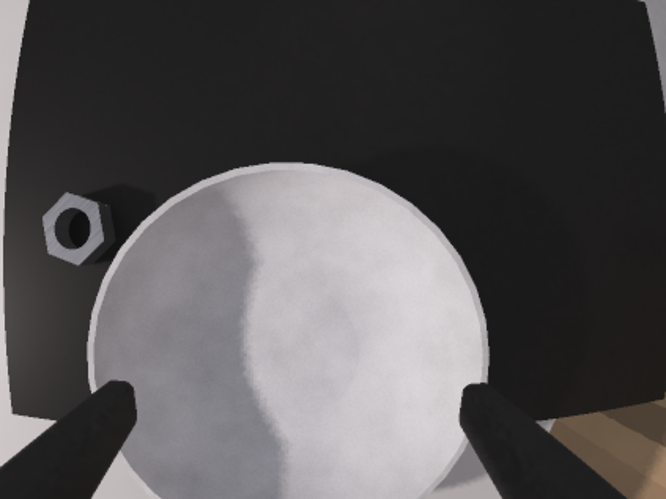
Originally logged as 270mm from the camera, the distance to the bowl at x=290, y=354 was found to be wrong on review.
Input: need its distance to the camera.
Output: About 237mm
